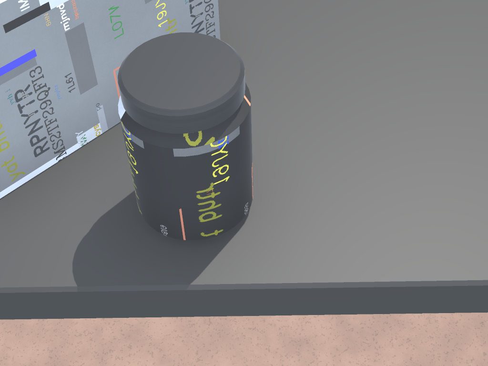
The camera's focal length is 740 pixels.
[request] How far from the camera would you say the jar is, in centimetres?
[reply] About 33.9 cm.
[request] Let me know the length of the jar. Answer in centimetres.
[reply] I'd say 10.6 cm.
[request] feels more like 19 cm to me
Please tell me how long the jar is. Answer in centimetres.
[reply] I'd put the jar at 10.6 cm.
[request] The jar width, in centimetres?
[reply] Around 6.2 cm, I'd say.
